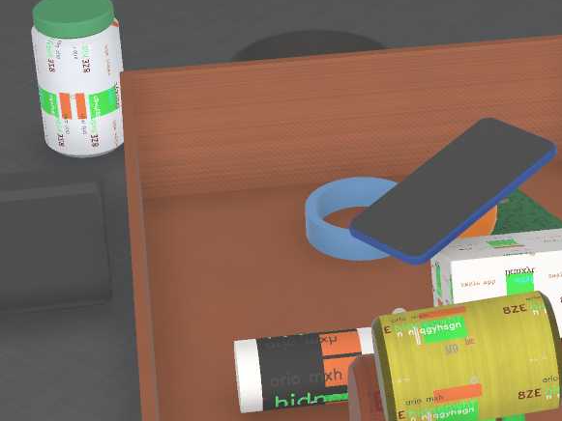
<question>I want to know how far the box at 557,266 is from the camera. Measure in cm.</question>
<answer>roughly 127 cm</answer>
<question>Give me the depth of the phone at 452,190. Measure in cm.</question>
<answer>roughly 134 cm</answer>
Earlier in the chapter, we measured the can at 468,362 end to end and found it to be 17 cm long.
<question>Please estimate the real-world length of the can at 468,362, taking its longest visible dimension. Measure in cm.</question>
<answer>17 cm</answer>
